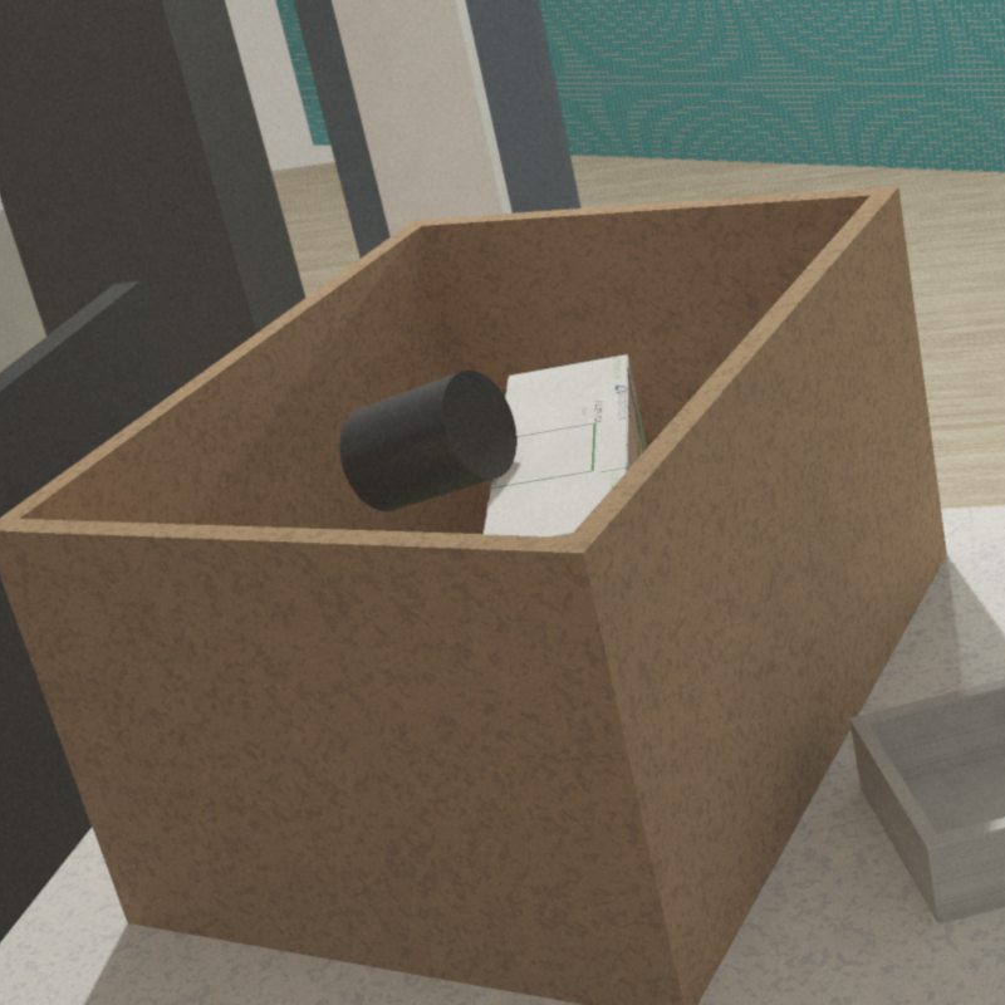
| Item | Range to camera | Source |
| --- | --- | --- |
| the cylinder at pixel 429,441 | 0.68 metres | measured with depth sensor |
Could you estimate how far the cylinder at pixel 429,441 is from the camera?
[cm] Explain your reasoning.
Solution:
Distance from the camera ~ 68.0 cm (as stated)
No estimate is needed, so the answer is 68.0 cm.
